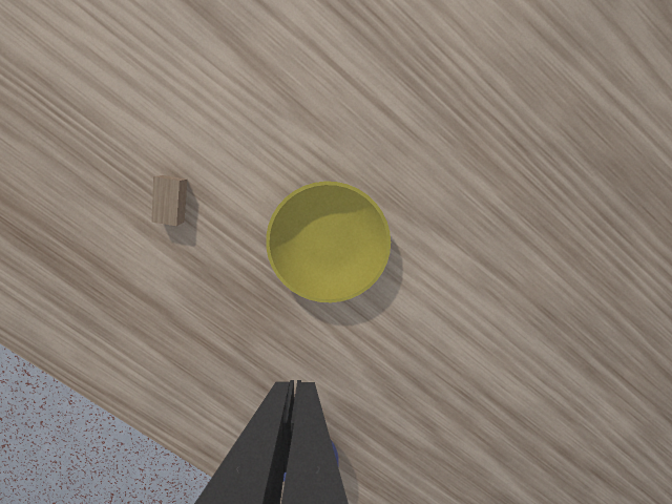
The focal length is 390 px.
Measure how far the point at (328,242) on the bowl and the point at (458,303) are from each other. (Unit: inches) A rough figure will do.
About 5 inches.
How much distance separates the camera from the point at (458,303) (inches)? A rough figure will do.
About 14 inches.
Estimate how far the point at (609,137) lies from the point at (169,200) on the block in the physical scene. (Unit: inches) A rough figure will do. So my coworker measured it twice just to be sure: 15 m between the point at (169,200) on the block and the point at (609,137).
That 15 m doesn't fit this picture. I'd estimate 15 inches.
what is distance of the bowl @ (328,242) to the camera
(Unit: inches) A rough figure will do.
About 14 inches.
